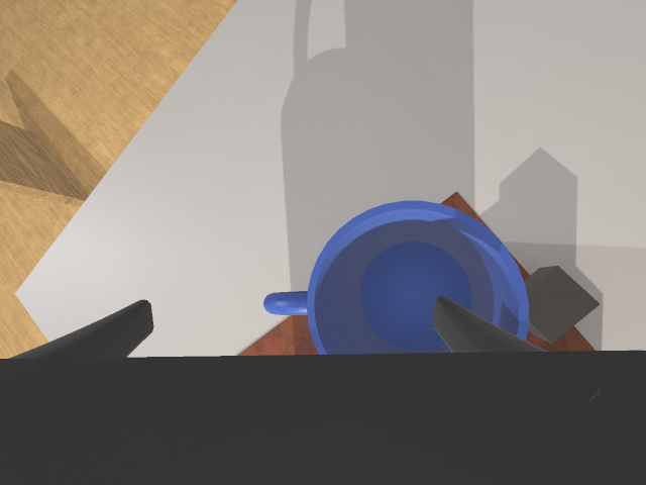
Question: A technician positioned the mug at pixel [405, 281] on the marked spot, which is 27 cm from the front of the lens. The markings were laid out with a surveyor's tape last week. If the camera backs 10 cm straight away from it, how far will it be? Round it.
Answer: 37 cm

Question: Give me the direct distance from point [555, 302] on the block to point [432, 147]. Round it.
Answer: 14 cm

